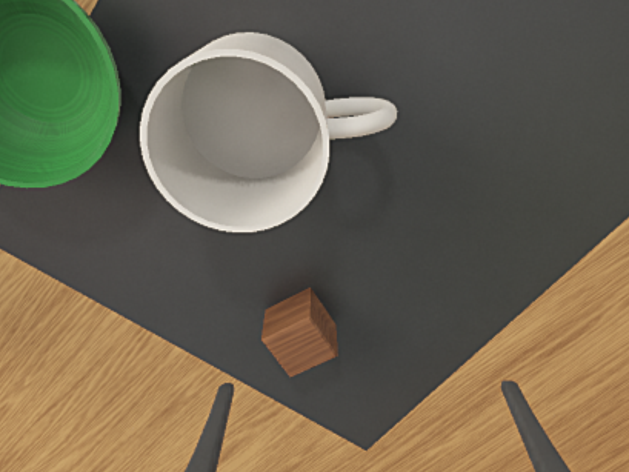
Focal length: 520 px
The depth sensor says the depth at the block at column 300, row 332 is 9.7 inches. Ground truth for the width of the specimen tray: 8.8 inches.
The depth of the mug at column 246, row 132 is 9 inches.
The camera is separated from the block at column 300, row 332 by 9.7 inches.
